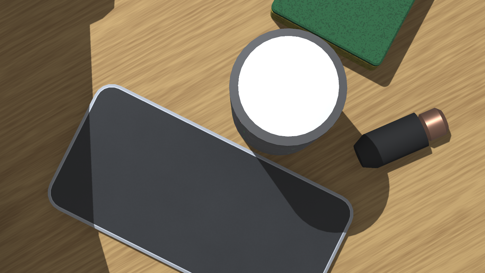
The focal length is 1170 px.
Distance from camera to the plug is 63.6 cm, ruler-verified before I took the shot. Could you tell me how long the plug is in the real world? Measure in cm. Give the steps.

Distance ≈ 63.6 cm (as stated)
Edge pixels: (357, 156), (445, 118)
Apparent size = √((445 − 357)² + (156 − 118)²) = 96 px
Actual size = distance × apparent size / focal length = 63.6 × 96 / 1170 = 5.2 cm
